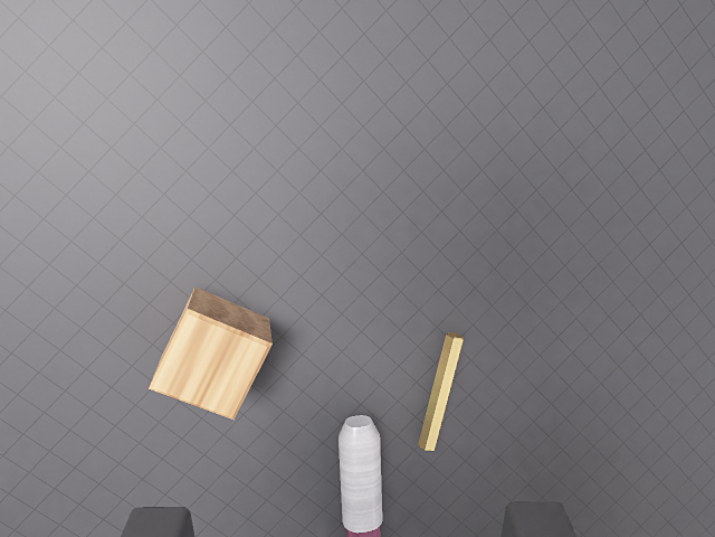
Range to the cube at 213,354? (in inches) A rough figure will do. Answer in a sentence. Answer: I'd say 6 in.
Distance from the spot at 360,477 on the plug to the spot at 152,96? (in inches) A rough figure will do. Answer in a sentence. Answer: I'd say 6 in.
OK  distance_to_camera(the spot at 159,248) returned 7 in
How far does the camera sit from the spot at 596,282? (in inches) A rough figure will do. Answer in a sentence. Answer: The camera is 8 in from the spot at 596,282.
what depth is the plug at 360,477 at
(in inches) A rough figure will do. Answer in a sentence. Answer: It's 8 in away.
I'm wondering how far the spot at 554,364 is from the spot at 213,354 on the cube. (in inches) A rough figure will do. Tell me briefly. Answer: 5 in
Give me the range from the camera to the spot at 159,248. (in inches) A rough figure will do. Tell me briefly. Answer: Using the given value, 7 in.
